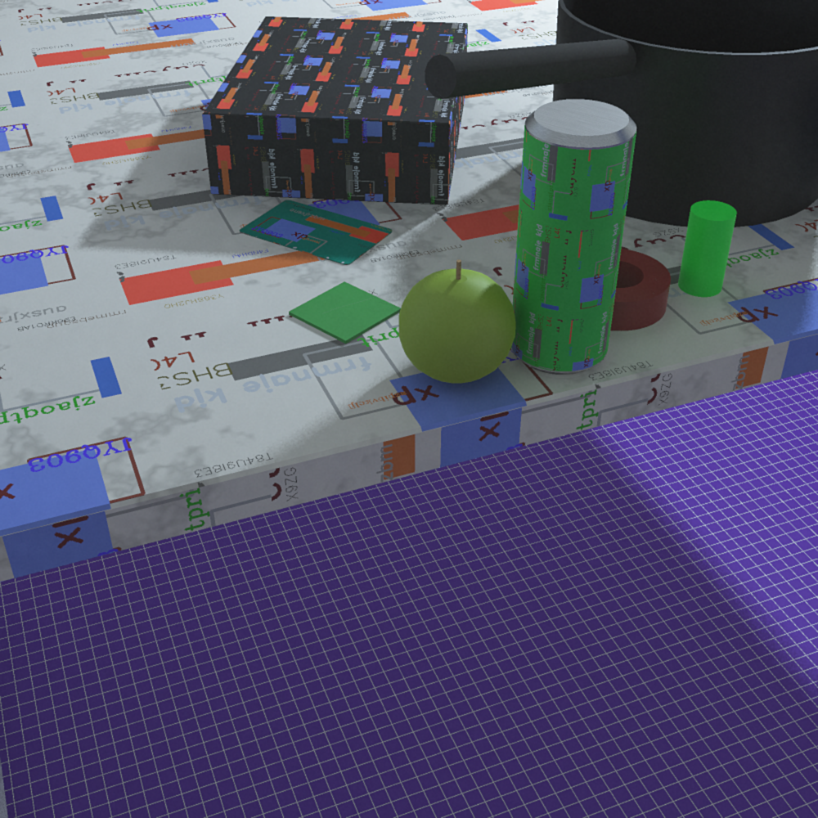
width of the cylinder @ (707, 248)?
I'd put it at 1 inch.
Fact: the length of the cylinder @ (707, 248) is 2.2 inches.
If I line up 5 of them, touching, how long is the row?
It works out to 11 inches.
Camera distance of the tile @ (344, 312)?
25.3 inches.
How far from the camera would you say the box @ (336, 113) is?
28.9 inches from the camera.
